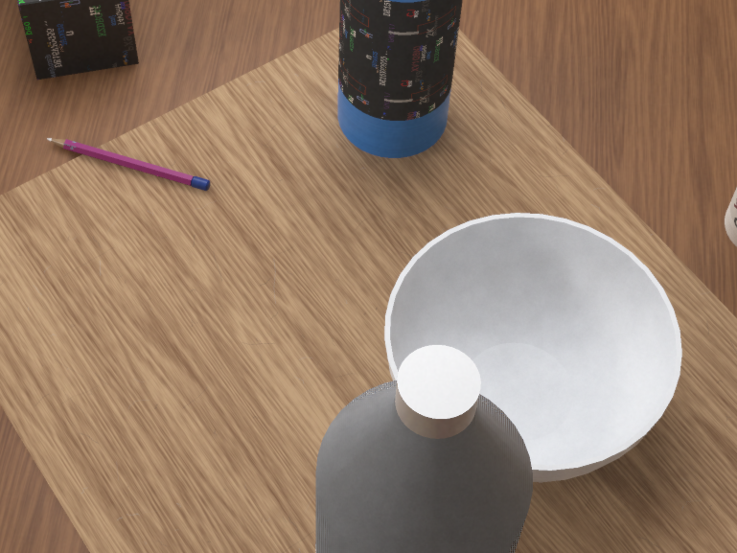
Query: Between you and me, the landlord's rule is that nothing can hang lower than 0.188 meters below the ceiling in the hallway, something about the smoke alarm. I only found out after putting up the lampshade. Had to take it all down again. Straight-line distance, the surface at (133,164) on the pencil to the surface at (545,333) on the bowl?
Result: 0.294 meters
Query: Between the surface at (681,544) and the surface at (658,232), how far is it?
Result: 0.217 meters
